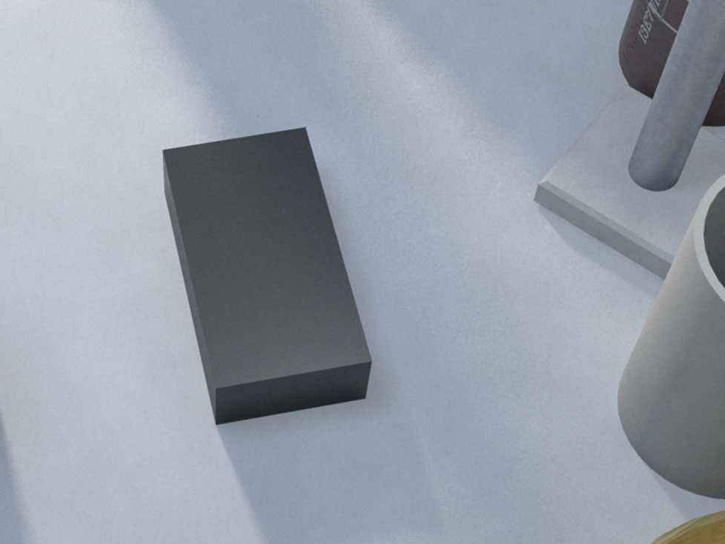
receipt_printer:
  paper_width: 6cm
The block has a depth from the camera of 57cm.
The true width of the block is 6cm.
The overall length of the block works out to 11cm.
